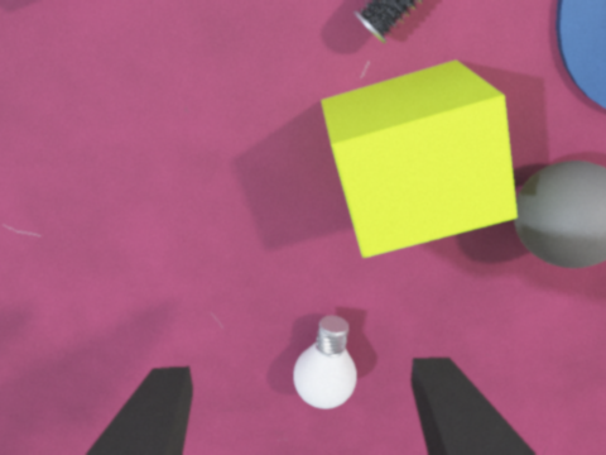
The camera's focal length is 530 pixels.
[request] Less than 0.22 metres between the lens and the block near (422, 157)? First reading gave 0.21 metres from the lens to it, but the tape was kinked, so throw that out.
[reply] yes
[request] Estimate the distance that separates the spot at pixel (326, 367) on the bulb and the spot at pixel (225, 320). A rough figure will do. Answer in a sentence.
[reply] They're about 0.05 metres apart.
